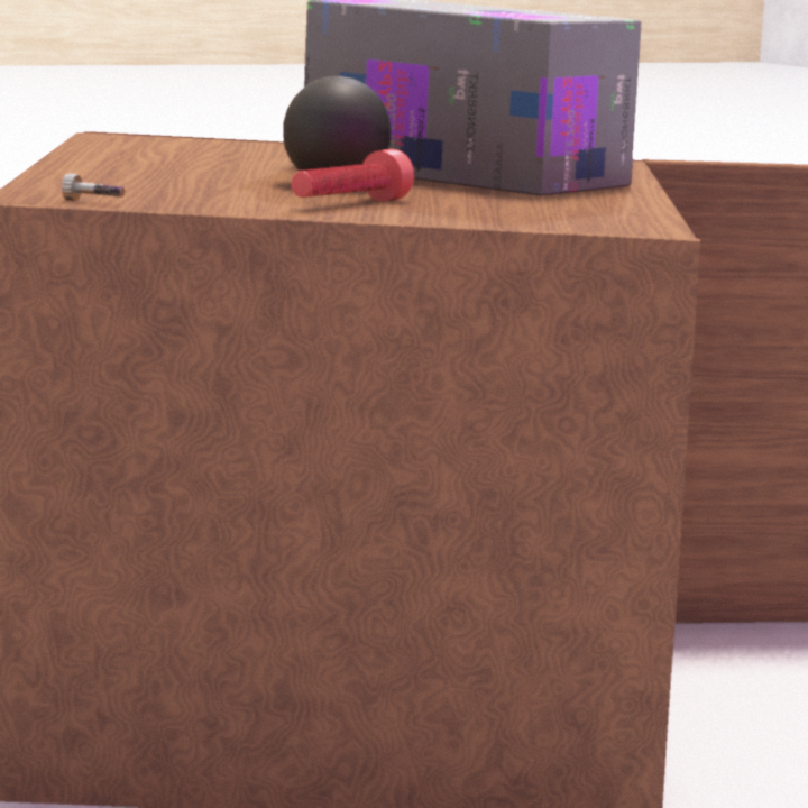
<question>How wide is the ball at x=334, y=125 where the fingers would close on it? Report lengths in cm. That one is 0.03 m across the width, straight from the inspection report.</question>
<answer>3</answer>
